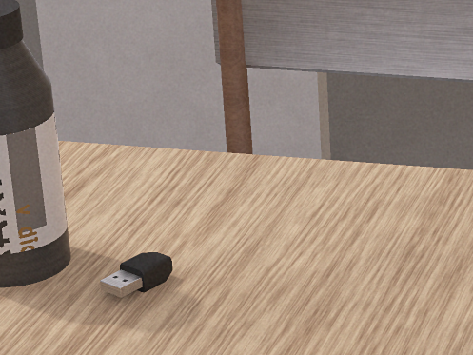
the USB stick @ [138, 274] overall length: 3 centimeters.
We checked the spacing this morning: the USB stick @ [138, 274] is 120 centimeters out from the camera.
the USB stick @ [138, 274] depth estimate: 120 centimeters.
